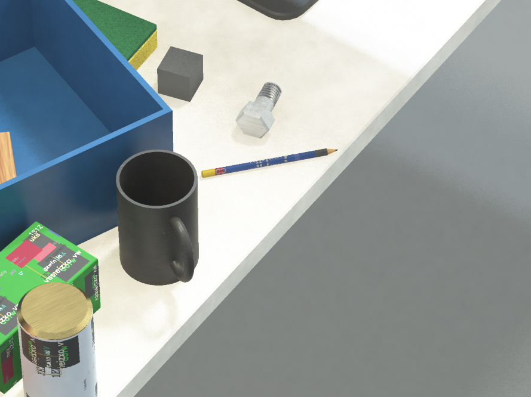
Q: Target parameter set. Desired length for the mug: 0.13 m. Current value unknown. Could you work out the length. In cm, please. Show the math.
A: Depth ≈ 258.2 cm
Opposite edges: (156, 149), (159, 285)
Apparent size = sqrt((159 - 156)^2 + (285 - 149)^2) = 136 px
Focal length ≈ 2800 px
Actual size = depth * apparent size / focal length = 258.2 * 136 / 2800 = 12.5 cm
